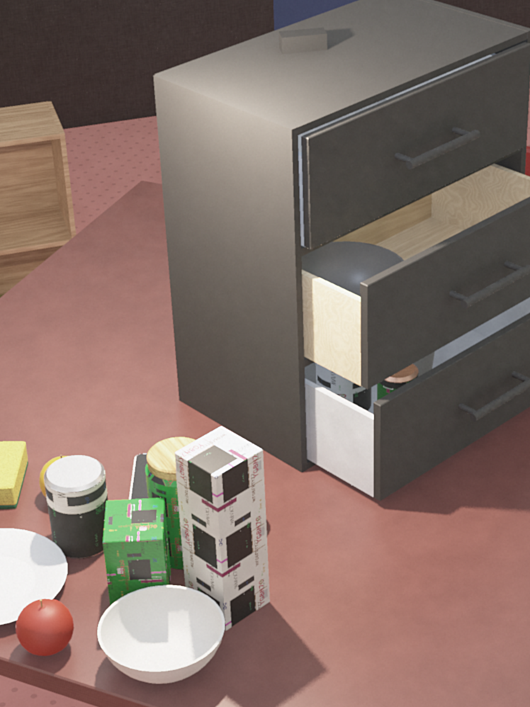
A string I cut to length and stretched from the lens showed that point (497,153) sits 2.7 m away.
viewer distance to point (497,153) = 2.7 m.
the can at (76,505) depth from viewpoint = 2.44 m.
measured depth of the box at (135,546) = 2.3 m.
